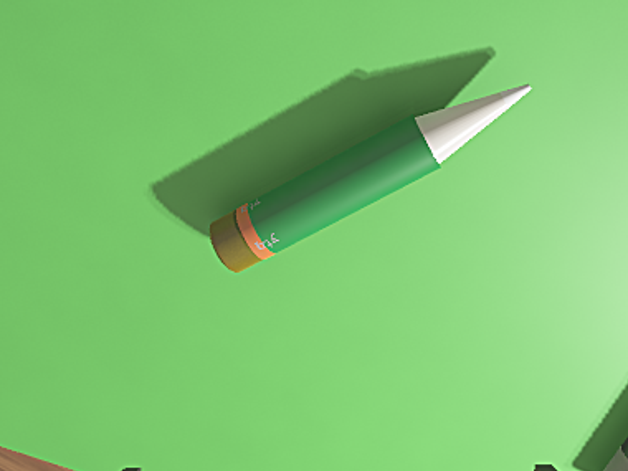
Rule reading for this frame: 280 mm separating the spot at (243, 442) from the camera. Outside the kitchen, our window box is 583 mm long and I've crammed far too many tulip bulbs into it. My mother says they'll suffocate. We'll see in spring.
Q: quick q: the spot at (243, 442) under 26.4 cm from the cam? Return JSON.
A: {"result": false}
